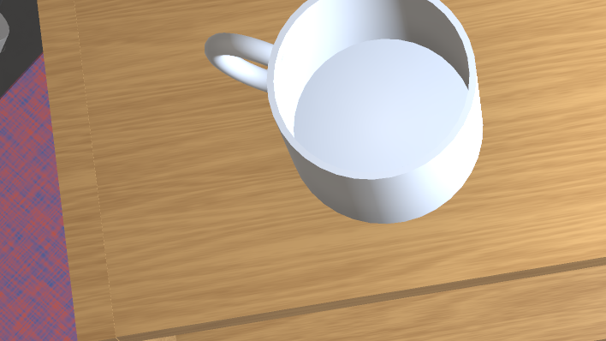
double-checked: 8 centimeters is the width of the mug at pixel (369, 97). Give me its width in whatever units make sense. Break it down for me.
Actual size = 8.0 cm, as given
No estimate is needed, so the answer is 8.0 cm.
